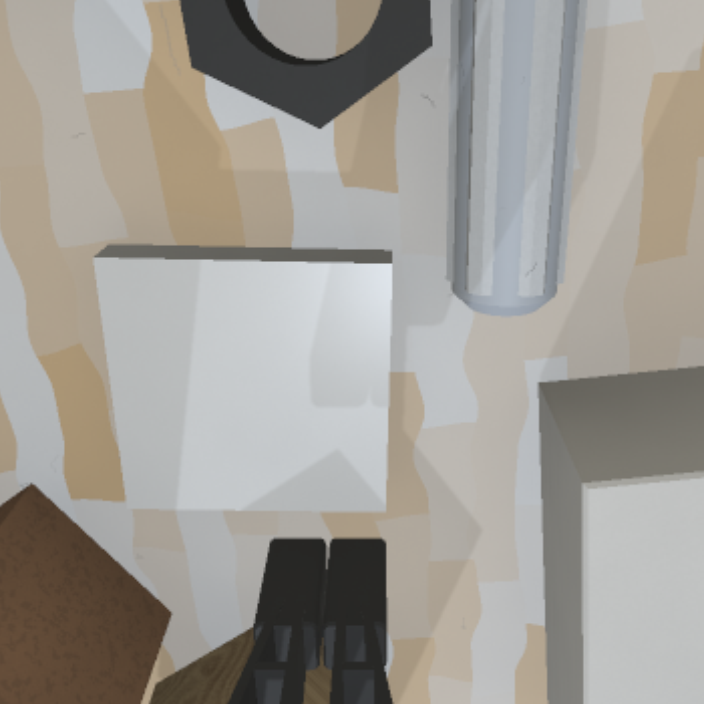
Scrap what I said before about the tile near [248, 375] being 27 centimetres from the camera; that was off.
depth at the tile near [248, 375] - 16 centimetres
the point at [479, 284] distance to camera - 14 centimetres
